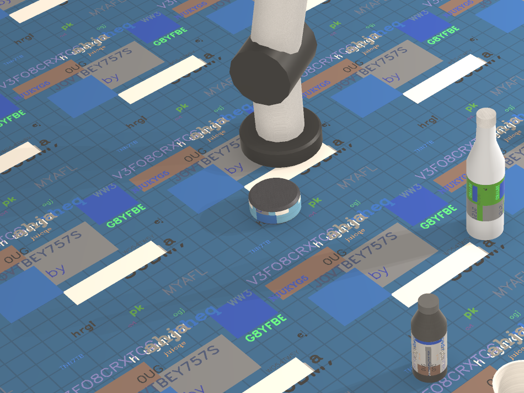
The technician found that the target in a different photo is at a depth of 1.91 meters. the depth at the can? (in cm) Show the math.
True size ~ 8.3 cm
Endpoints: (249, 204), (300, 198)
Size in the image = sqrt((300 - 249)**2 + (204 - 198)**2) = 51 px
Focal length ~ 1610 px
Depth = focal length * true size / size in the image = 1610 * 8.3 / 51 = 262.0 cm
